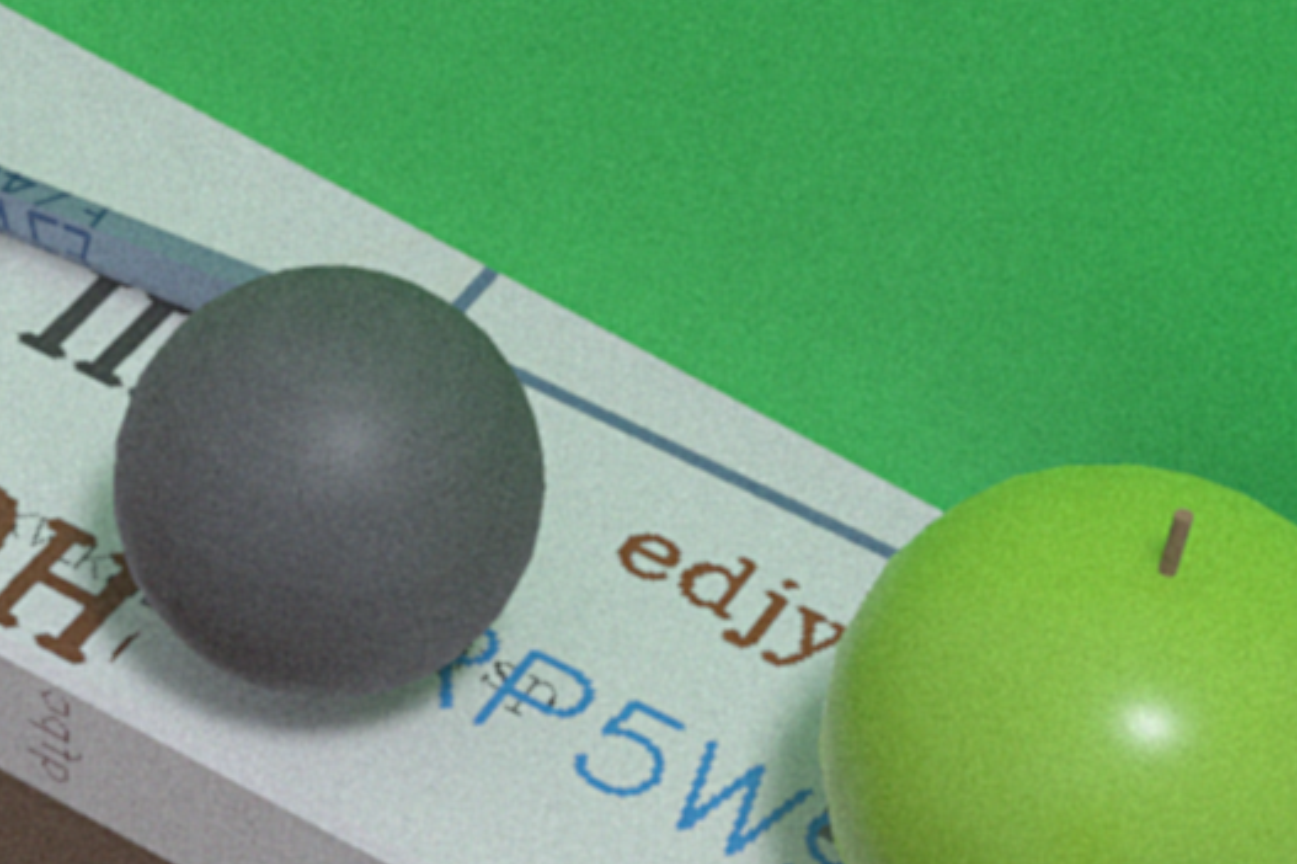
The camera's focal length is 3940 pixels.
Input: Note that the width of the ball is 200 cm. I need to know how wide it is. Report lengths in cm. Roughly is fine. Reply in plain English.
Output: I think there's been a mix-up: it looks like 6 cm, not 200 cm.
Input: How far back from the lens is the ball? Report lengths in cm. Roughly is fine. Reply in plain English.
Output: The depth is 53 cm.
